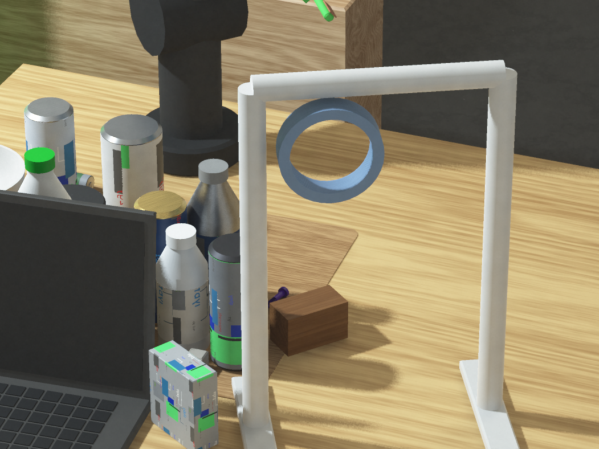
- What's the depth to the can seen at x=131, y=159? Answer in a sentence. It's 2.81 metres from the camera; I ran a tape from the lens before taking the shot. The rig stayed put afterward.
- That's given as 2.81 metres.
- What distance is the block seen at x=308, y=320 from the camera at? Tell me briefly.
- 2.66 metres.
